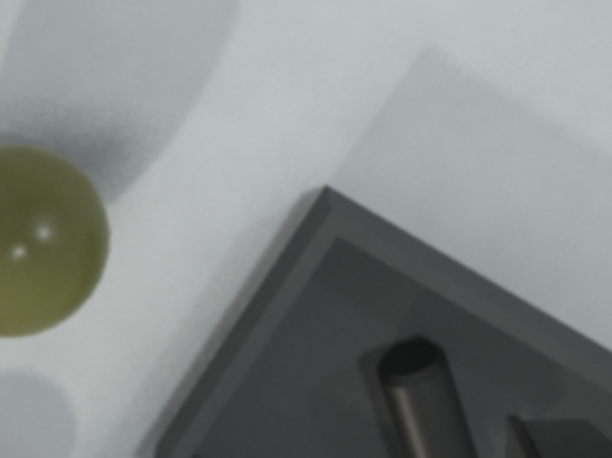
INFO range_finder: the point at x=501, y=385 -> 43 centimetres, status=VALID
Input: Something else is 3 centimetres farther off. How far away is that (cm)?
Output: 46 centimetres
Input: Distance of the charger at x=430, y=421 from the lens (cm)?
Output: 39.6 centimetres
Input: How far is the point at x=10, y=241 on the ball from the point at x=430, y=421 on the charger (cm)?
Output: 16.7 centimetres
